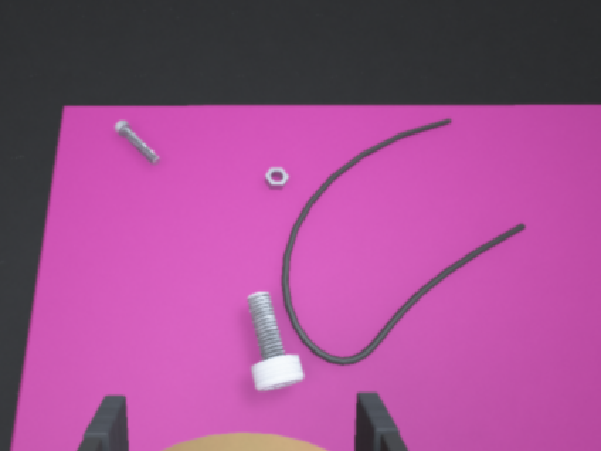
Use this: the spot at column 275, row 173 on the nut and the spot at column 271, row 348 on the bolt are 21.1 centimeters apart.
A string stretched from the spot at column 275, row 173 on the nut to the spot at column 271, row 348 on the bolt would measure 21.1 centimeters.
